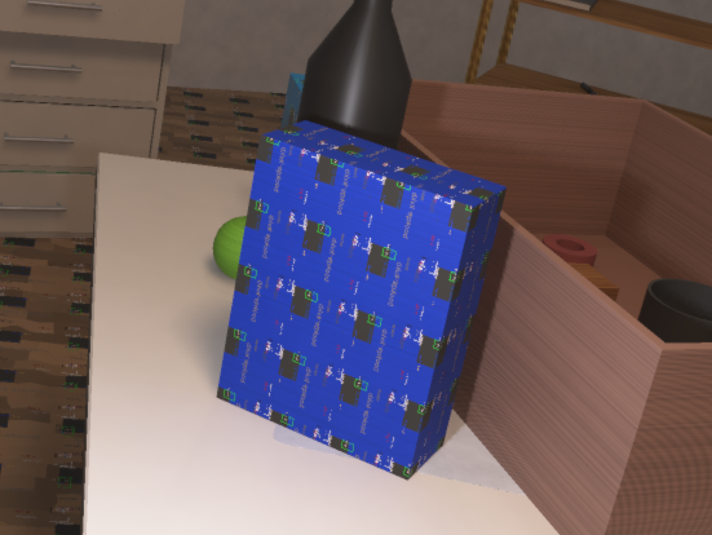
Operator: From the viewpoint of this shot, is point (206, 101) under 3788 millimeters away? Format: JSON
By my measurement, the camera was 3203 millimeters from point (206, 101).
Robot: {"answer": true}
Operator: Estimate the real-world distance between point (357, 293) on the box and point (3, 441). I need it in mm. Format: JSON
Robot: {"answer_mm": 1030}
